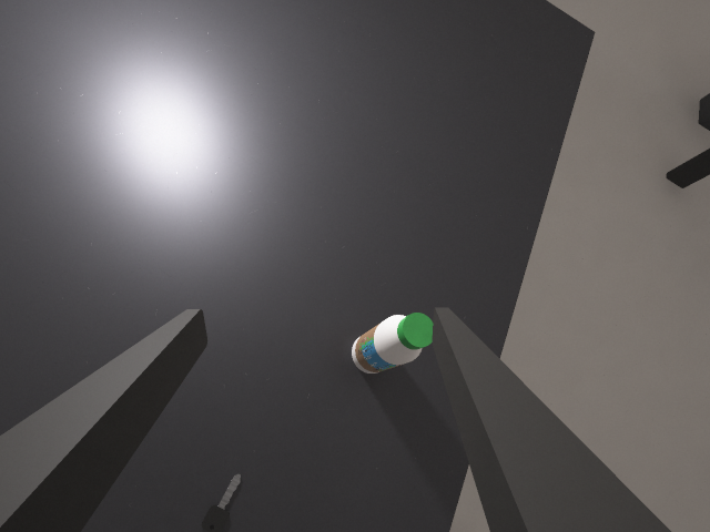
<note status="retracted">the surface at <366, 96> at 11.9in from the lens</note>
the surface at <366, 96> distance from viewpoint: 23.4in
